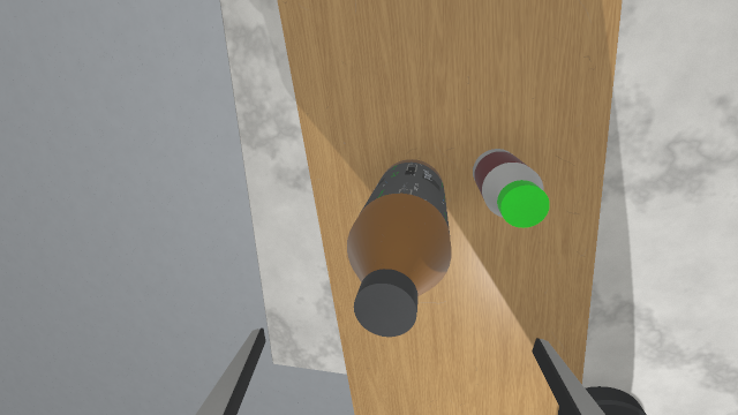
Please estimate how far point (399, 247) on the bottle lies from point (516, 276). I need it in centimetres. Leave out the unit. 22.8
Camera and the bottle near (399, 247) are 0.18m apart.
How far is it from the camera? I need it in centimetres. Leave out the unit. 18
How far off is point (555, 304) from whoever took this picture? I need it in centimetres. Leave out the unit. 36
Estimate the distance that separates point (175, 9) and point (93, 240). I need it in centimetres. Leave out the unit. 131.7
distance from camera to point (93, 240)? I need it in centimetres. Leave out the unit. 177.2
